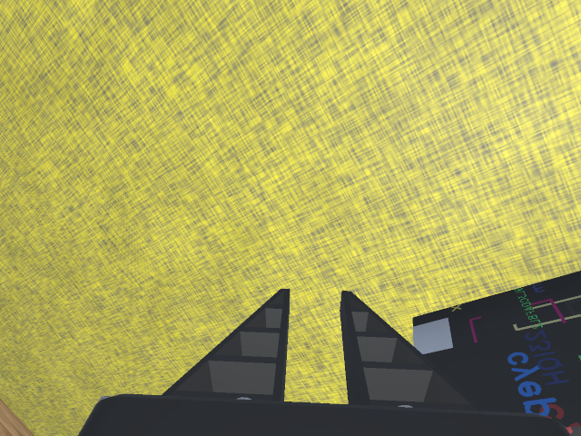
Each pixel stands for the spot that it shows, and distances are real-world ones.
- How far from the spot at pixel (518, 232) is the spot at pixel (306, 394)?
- roughly 22.5 cm
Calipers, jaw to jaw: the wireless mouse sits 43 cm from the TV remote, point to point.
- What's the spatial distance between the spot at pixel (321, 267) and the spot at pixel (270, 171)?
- roughly 8.1 cm
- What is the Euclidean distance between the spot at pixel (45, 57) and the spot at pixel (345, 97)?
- roughly 22.7 cm
